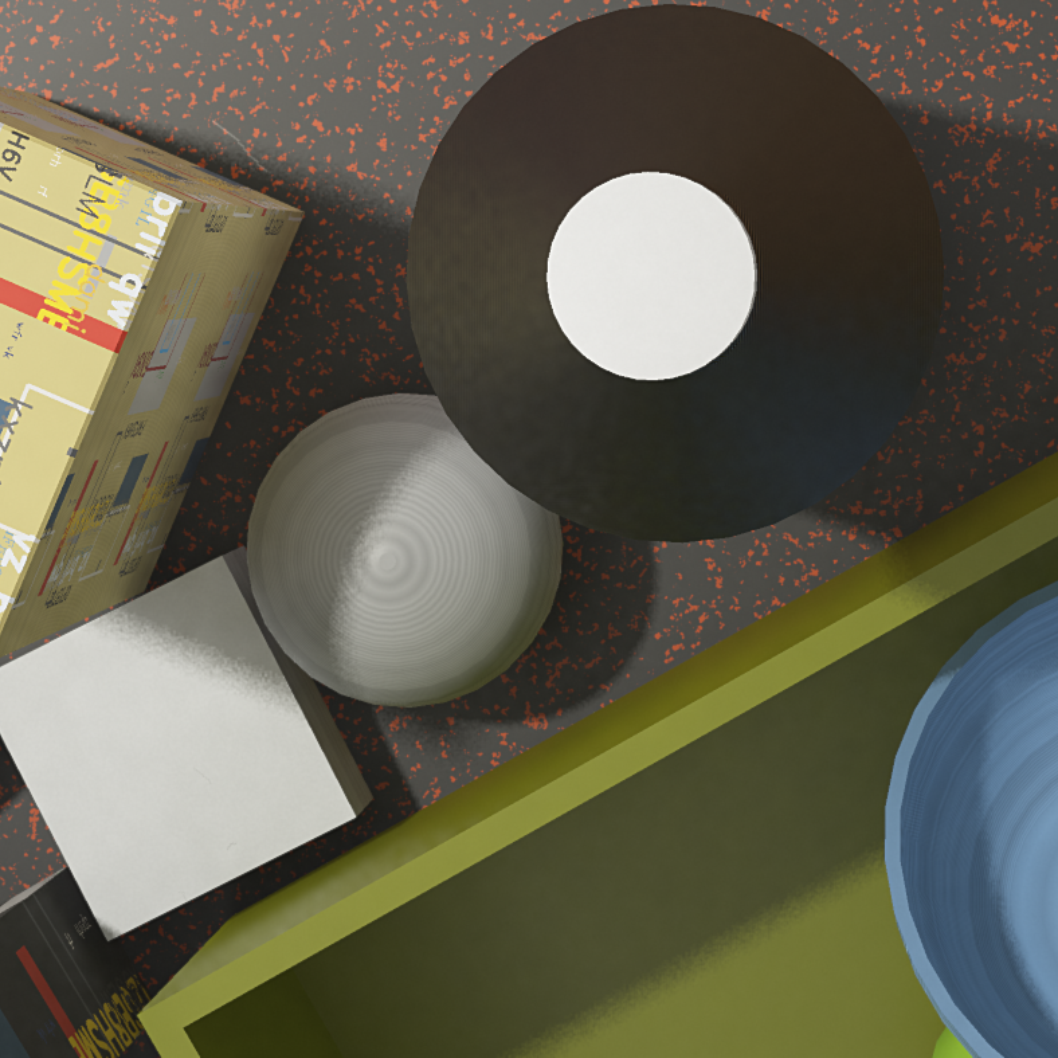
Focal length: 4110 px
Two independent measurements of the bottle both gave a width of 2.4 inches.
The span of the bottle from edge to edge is 2.4 inches.
